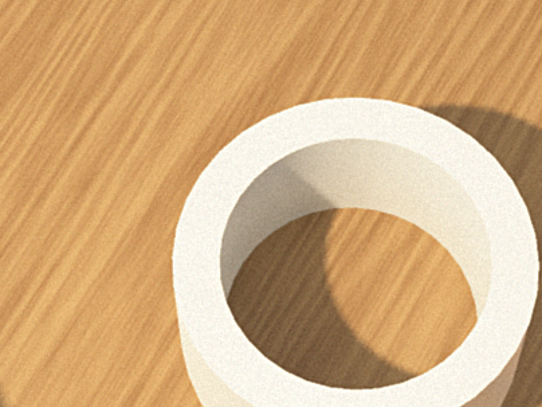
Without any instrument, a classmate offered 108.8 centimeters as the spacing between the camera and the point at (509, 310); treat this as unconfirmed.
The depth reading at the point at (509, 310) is 58 centimeters.
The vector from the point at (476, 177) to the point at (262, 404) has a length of 9.1 centimeters.
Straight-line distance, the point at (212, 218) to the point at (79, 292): 6.3 centimeters.
